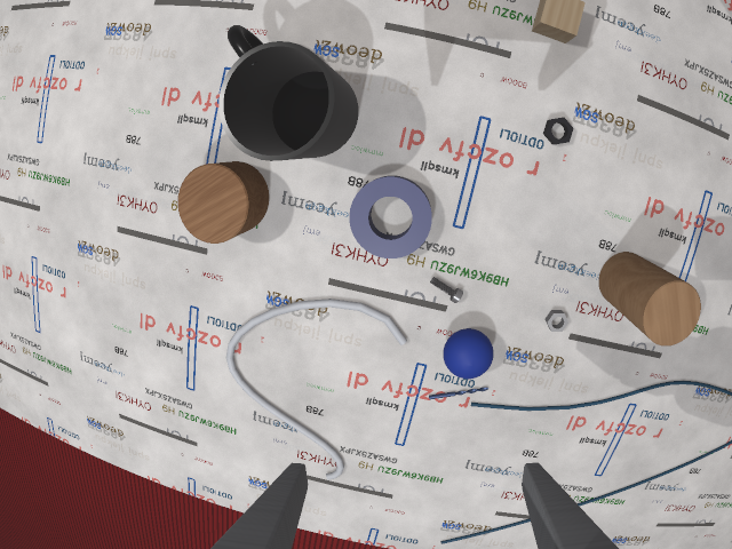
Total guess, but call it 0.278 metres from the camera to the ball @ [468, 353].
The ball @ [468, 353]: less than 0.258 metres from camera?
Nope.
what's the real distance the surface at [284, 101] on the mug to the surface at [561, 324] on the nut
0.282 metres.
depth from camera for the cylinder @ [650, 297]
0.258 metres.
